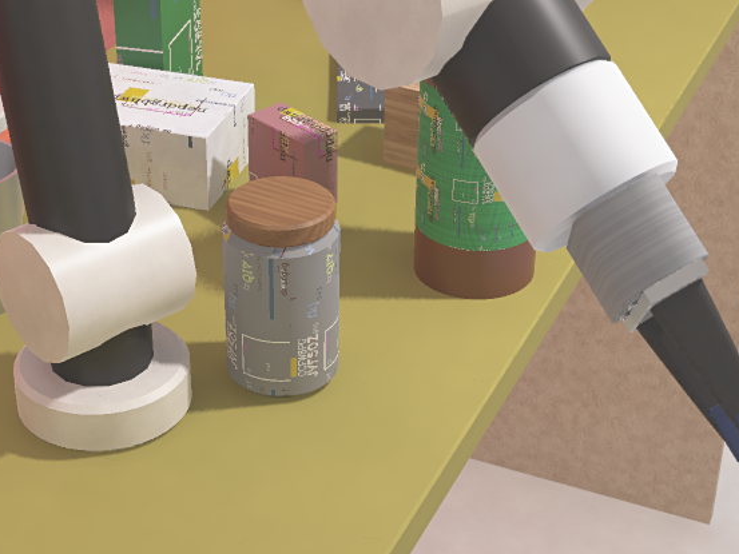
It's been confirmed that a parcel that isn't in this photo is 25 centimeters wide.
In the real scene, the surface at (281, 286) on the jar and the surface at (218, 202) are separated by 28.6 centimeters, point to point.
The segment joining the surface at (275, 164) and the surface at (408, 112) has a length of 13.7 centimeters.
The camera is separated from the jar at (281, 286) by 97.6 centimeters.
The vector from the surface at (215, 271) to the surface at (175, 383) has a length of 18.8 centimeters.
